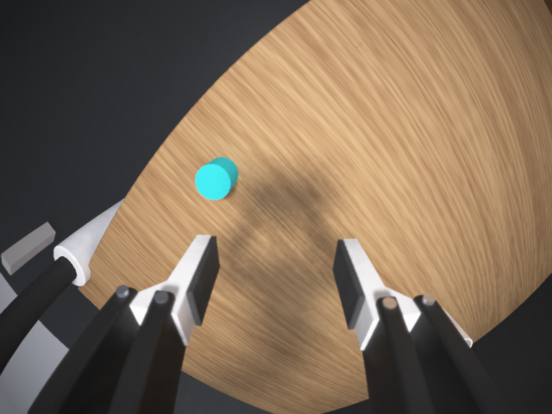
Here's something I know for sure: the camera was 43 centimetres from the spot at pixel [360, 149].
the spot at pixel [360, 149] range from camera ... 43 centimetres
